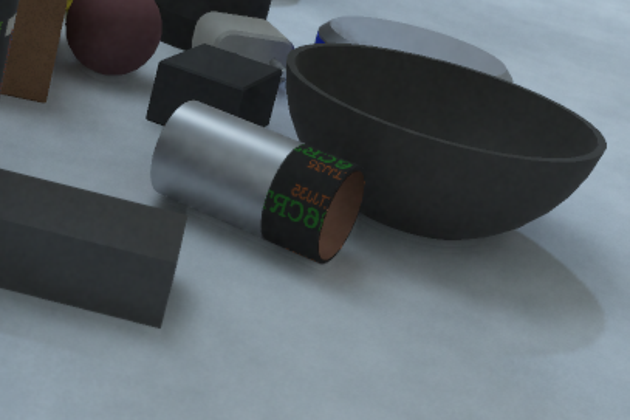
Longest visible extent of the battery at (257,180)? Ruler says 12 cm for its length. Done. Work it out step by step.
True size ≈ 12.0 cm (as stated)
So the length is 12.0 cm.
